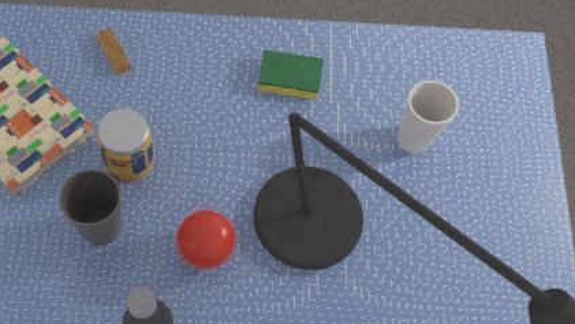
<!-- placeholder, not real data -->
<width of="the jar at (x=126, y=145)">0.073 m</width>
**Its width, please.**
roughly 0.071 m

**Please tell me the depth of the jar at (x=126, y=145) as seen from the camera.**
roughly 1.008 m

